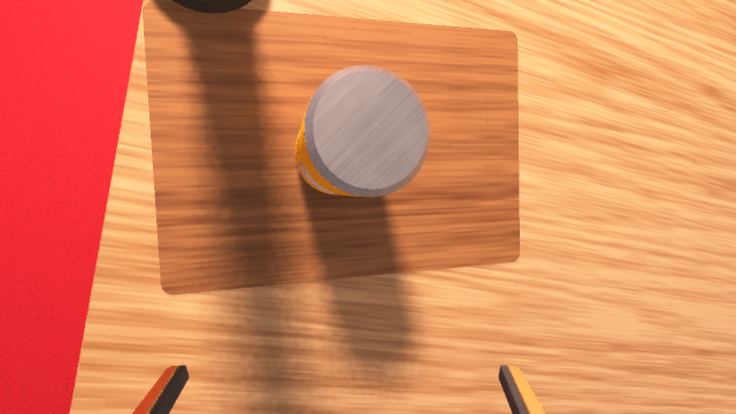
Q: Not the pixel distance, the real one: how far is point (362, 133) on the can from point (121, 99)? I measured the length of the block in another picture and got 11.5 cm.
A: 116.8 cm
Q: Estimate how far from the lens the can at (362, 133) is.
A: 17.3 cm
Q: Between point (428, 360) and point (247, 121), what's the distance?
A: 26 cm
